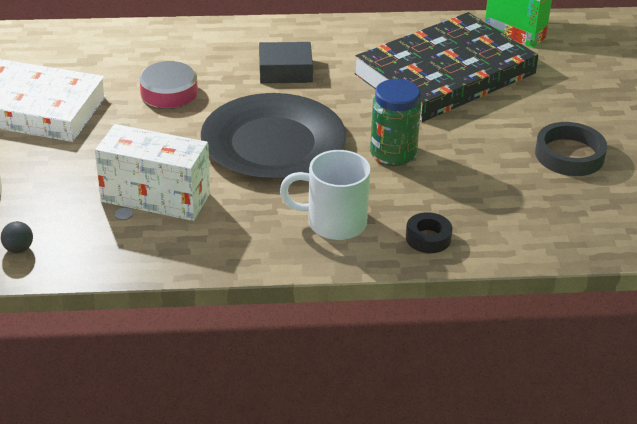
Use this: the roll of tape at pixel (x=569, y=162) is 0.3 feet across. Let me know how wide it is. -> It's 0.3 feet.
